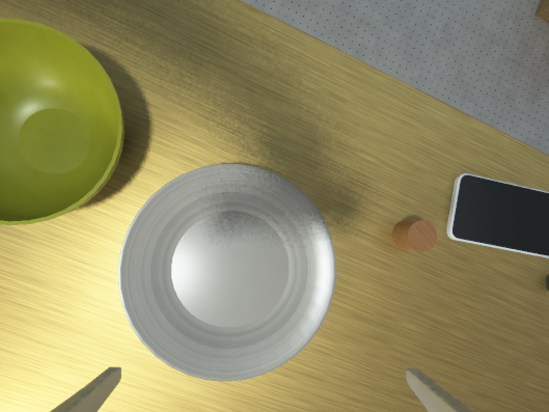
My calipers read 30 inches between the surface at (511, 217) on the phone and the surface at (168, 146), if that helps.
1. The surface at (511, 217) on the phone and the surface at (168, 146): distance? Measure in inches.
30 inches
